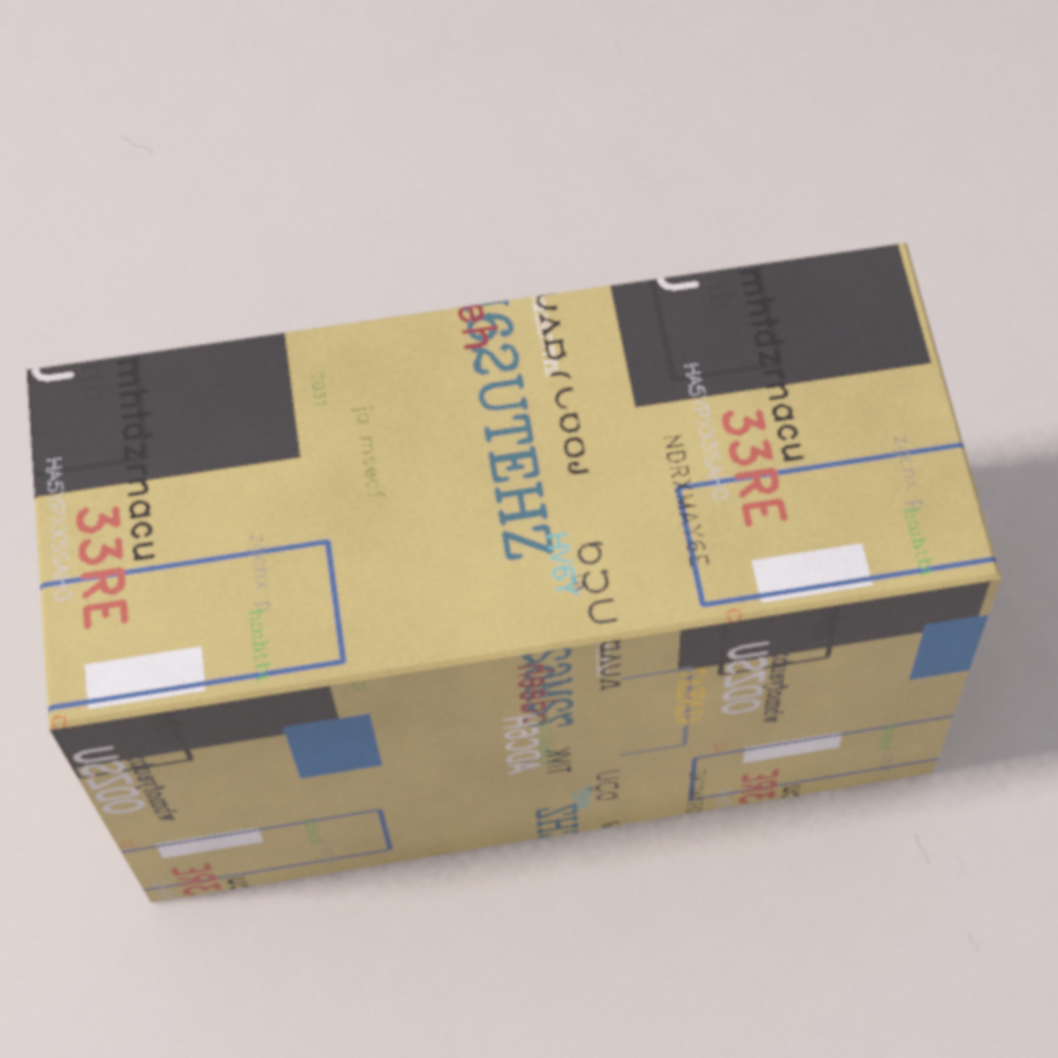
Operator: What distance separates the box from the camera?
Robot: Around 37 cm.
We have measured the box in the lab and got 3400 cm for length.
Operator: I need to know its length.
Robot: 3400 cm can't be right. It looks like about 15.6 cm.
